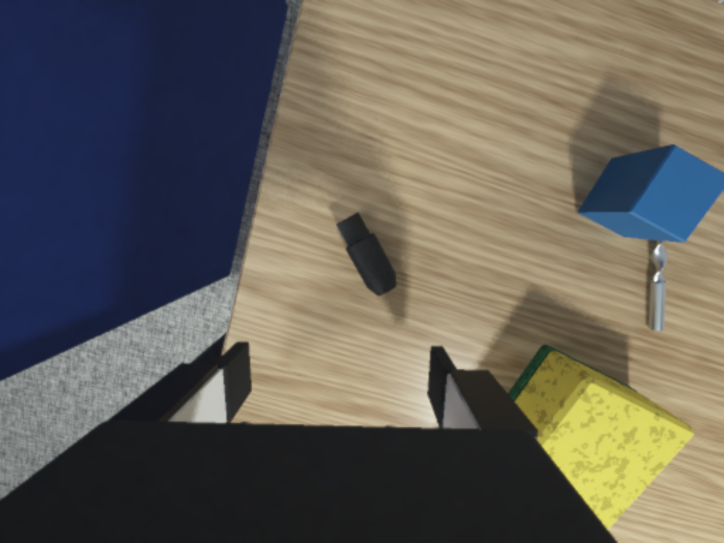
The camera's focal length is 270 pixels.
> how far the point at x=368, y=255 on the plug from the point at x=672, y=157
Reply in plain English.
Estimated: 12 cm.
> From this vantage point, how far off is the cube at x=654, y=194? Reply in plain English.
About 10.3 cm.
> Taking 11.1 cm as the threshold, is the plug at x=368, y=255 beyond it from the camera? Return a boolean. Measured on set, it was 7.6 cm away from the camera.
false
